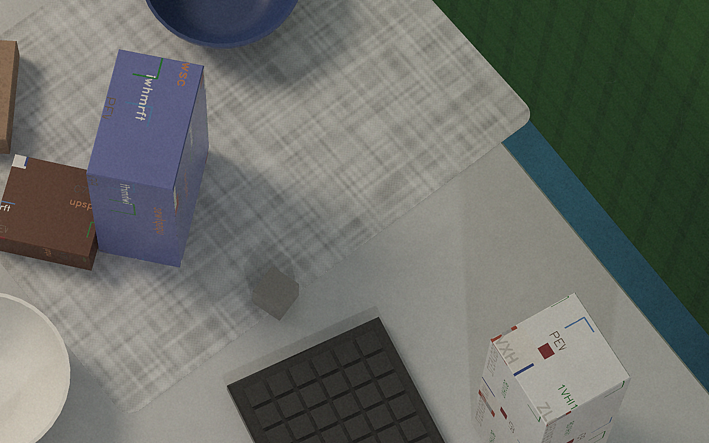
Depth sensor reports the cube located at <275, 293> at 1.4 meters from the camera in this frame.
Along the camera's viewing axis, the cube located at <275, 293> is 1.4 meters out.
